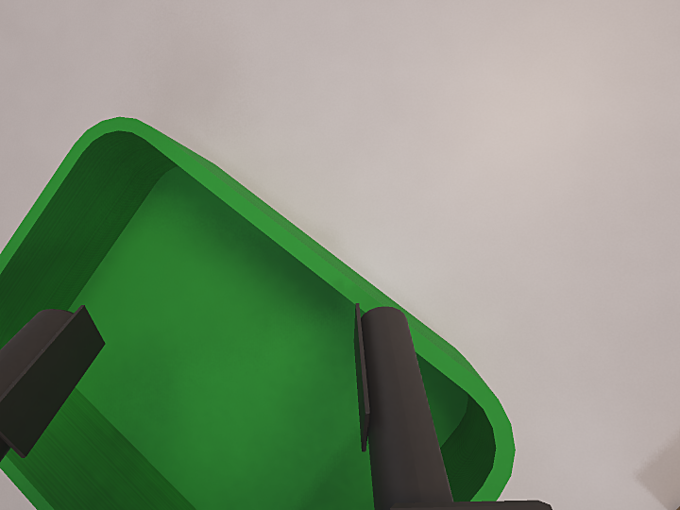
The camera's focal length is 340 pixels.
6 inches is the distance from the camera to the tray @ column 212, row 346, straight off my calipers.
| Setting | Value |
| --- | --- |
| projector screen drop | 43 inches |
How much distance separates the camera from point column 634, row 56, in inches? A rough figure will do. 5 inches
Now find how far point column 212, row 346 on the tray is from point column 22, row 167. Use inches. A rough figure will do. 6 inches
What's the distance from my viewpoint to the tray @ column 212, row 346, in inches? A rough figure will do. 6 inches
